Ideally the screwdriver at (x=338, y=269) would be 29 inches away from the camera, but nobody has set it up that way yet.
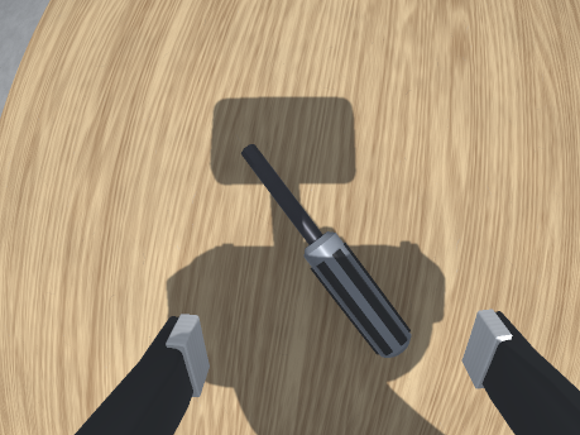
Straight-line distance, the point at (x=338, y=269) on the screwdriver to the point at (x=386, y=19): 7 inches.
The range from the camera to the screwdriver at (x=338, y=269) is 6 inches.
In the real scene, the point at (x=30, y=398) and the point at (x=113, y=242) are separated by 6 inches, point to point.
